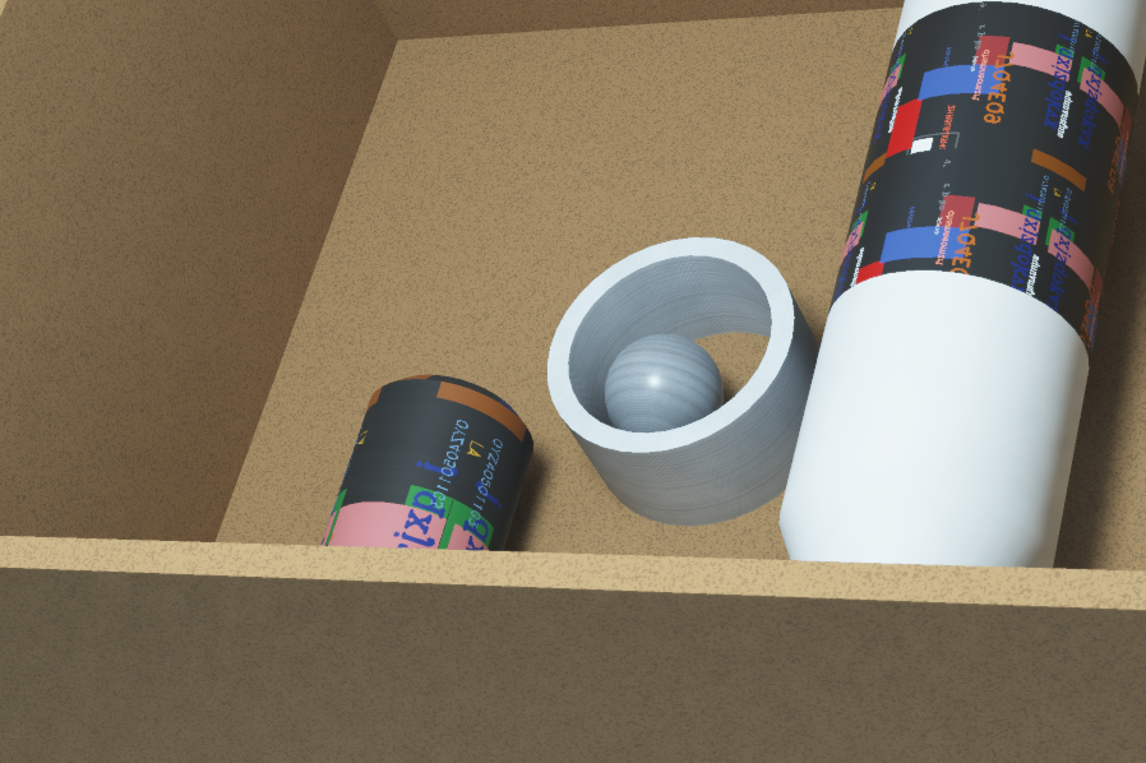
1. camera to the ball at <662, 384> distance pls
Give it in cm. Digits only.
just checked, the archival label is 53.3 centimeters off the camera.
99.6
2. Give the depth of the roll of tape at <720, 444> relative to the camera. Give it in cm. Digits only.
96.8
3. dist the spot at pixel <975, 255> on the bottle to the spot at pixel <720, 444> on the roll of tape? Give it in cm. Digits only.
11.4
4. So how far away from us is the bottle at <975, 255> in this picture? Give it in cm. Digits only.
91.7
